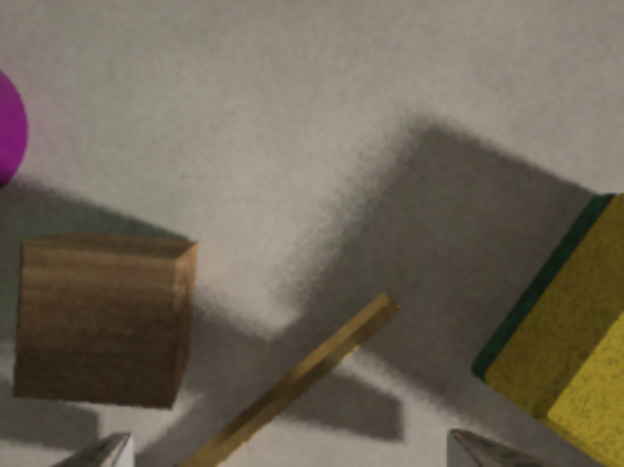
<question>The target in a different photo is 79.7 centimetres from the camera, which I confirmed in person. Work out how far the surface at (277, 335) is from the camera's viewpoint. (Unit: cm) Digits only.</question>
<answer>12.2</answer>
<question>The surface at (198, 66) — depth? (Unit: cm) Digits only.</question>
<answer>11.4</answer>
